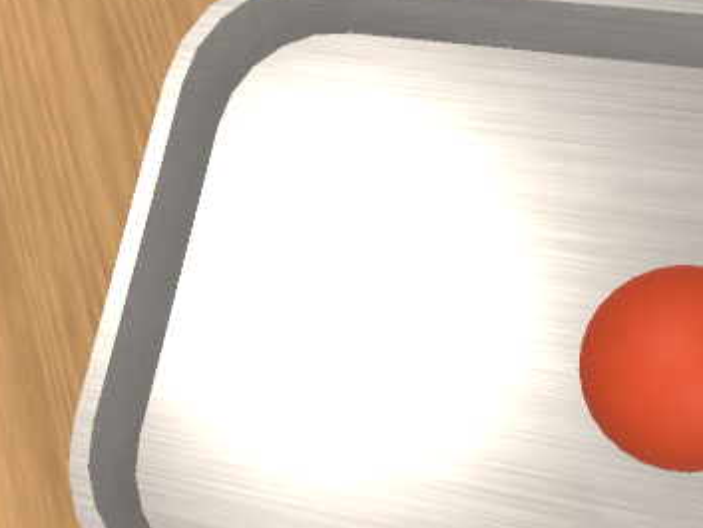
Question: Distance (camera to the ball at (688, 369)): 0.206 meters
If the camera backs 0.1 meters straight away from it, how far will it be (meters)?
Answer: 0.306 meters.

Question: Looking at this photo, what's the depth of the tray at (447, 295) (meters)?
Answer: Roughly 0.267 meters.

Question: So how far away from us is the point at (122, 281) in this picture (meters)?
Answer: Roughly 0.257 meters.

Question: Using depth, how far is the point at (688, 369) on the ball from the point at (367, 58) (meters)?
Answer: Roughly 0.13 meters.

